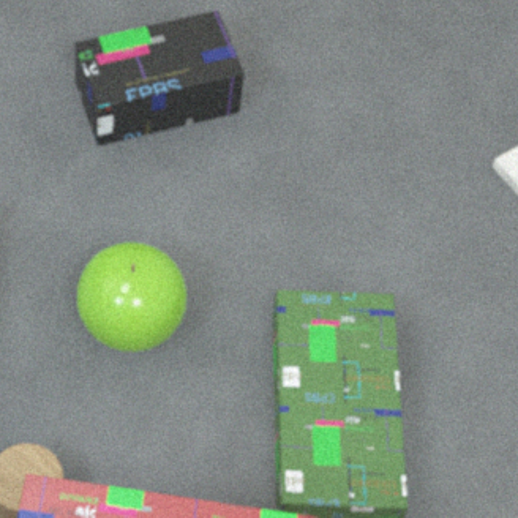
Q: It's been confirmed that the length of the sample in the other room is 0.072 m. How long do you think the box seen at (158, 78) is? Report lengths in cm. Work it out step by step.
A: Distance from the camera ~ 144.7 cm
Endpoints: (80, 96), (238, 58)
Size in pixels = sqrt((238 - 80)**2 + (96 - 58)**2) = 163 px
Focal length ~ 1790 px
Real size = distance from the camera * size in pixels / focal length = 144.7 * 163 / 1790 = 13.2 cm
